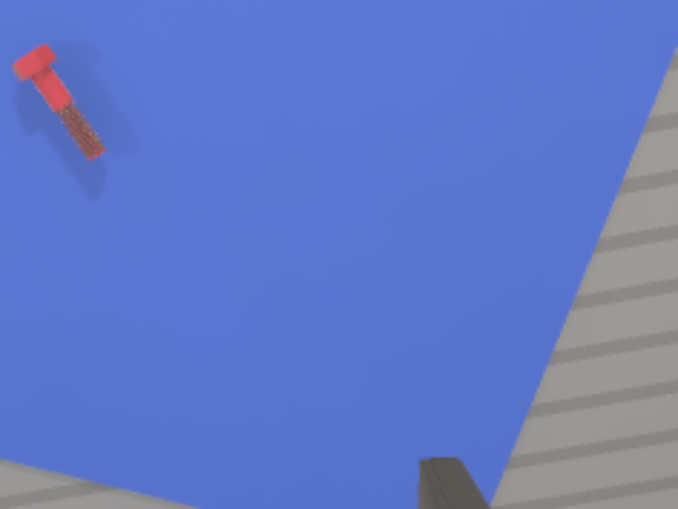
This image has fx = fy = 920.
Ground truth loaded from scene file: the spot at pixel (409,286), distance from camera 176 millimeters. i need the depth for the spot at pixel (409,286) 176 millimeters
